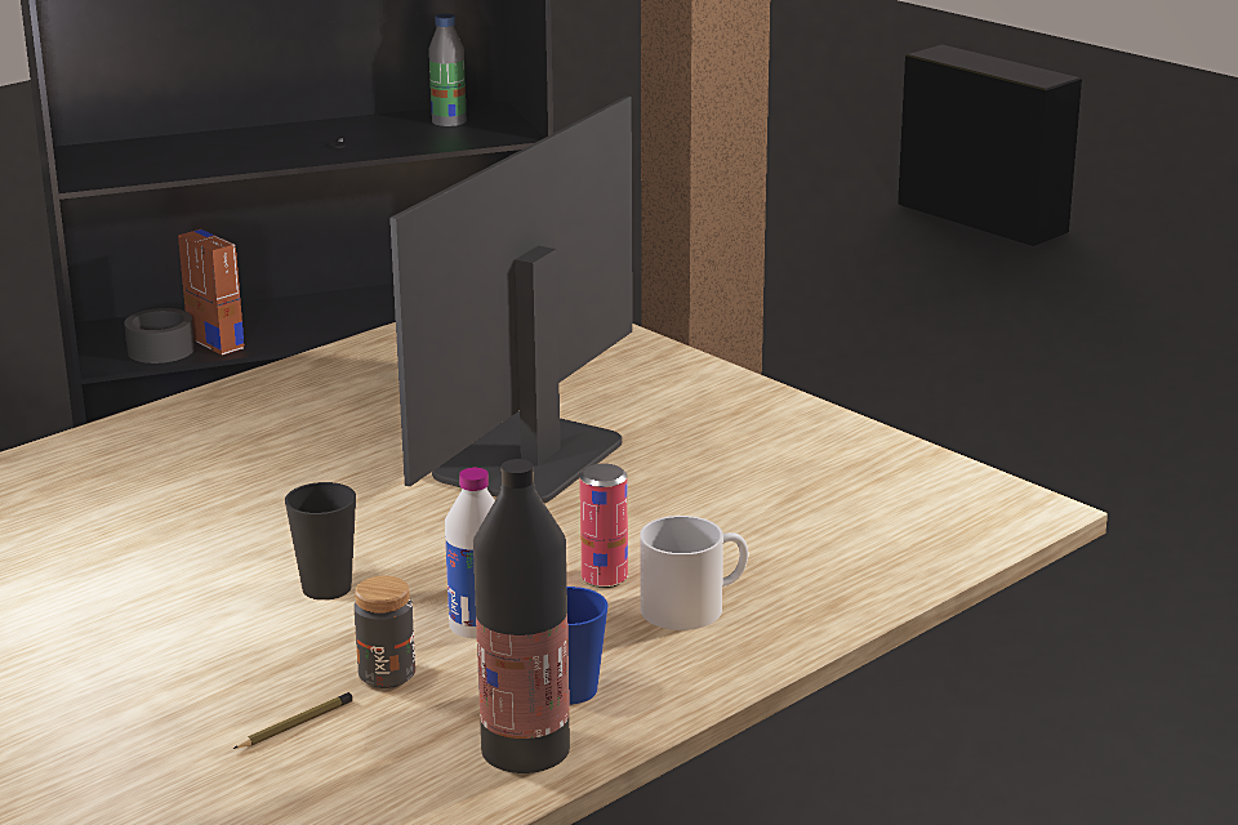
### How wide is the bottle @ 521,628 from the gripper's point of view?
About 0.3 ft.

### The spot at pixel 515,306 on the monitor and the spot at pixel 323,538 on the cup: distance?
About 1.4 ft.

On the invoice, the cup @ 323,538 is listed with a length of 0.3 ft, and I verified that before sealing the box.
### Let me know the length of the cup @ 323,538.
0.3 ft.

